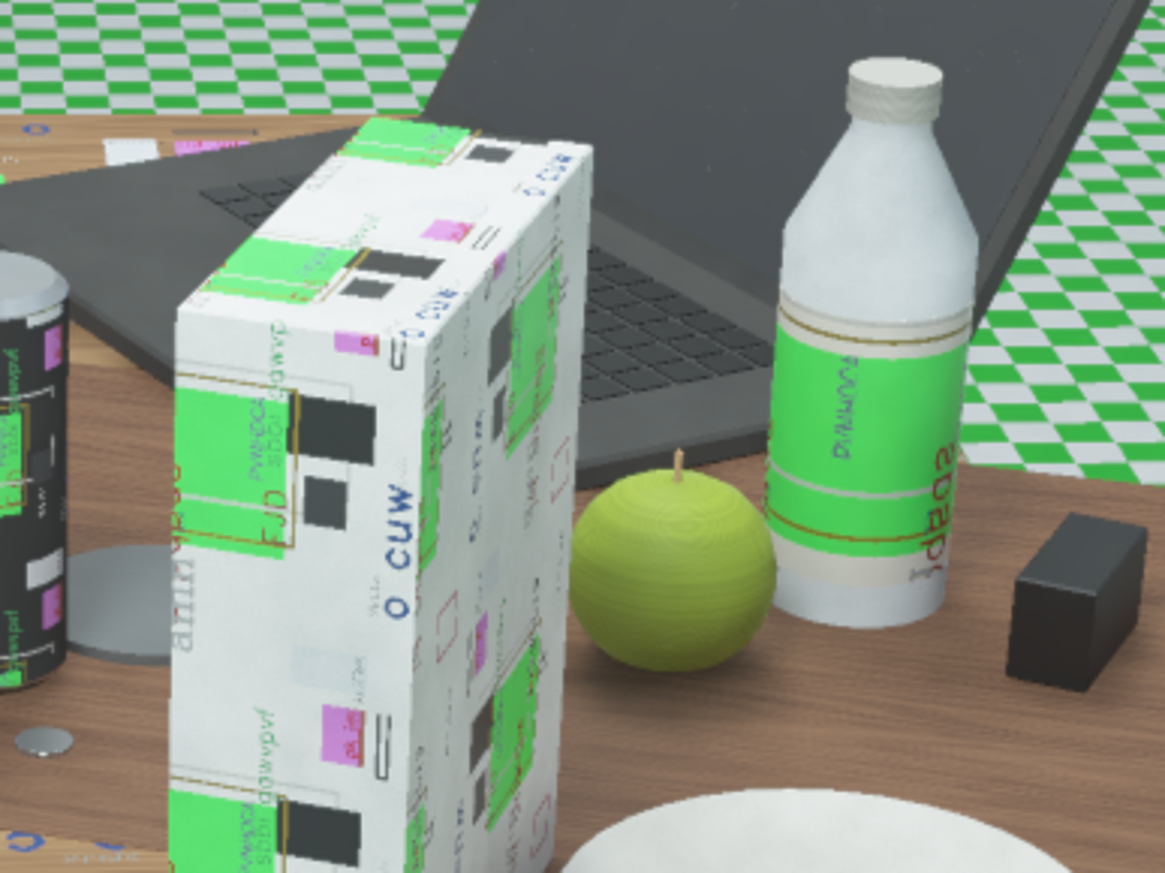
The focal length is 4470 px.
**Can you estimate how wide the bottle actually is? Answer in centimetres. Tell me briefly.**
About 6.2cm across.

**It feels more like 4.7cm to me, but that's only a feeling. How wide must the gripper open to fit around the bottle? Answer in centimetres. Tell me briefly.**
Something like 6.2cm.

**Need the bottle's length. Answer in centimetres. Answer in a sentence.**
I'd say 18.9cm.

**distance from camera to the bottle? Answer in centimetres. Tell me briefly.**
Estimated at 145.4cm.

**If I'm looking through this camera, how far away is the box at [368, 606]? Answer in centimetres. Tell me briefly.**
Somewhere near 113.5cm.

